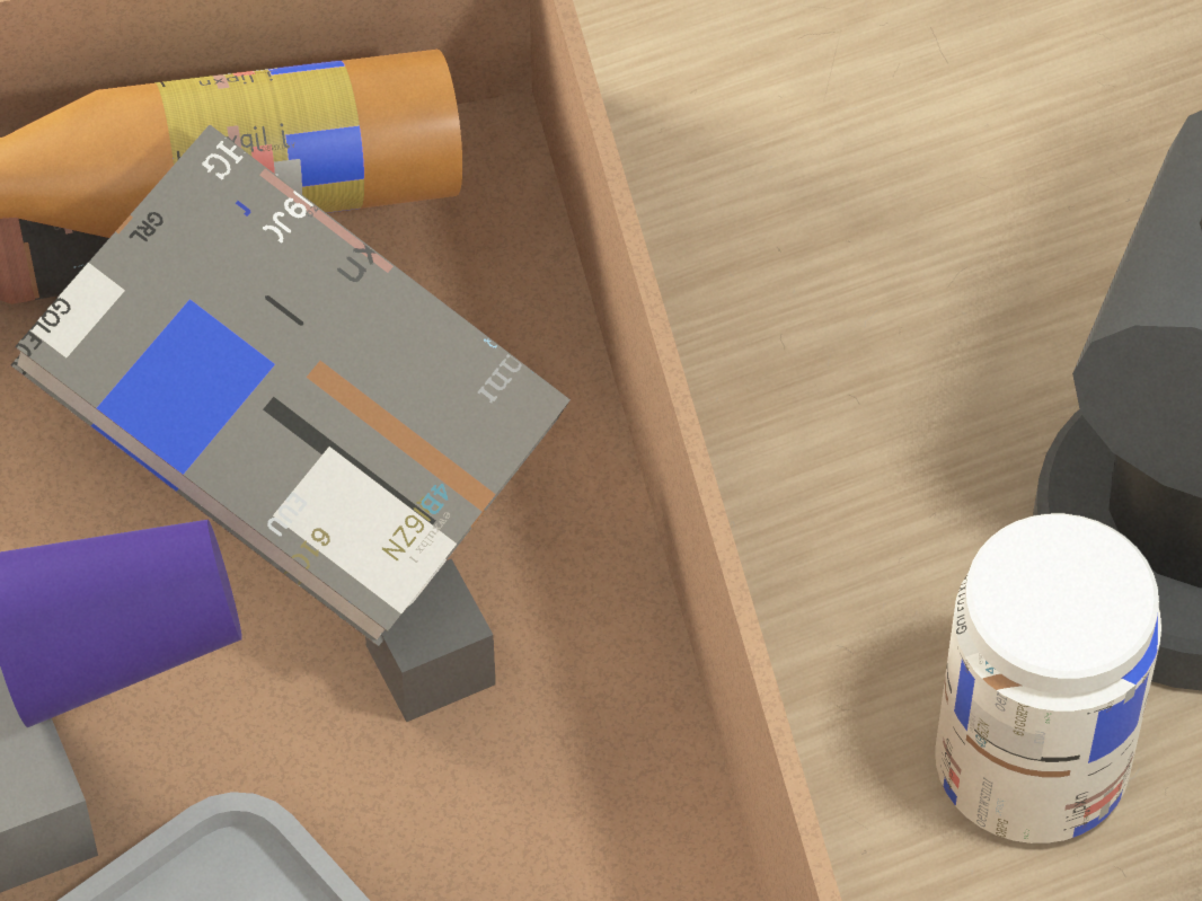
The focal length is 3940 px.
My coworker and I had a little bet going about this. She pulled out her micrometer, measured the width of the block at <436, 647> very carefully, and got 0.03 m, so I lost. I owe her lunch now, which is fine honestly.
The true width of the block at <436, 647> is 0.03 m.
